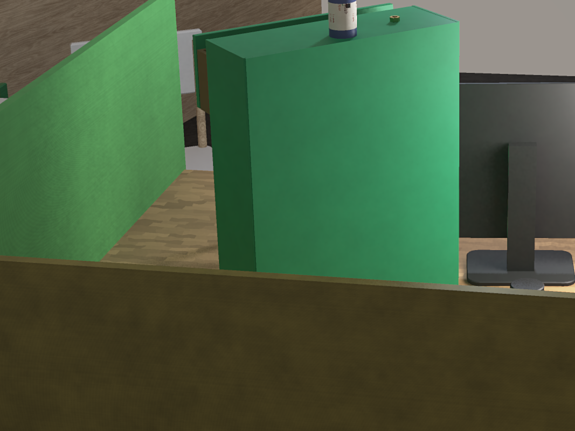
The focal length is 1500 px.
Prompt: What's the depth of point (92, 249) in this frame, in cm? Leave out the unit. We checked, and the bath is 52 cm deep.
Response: 319

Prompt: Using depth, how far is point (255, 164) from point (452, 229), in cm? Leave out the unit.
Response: 45

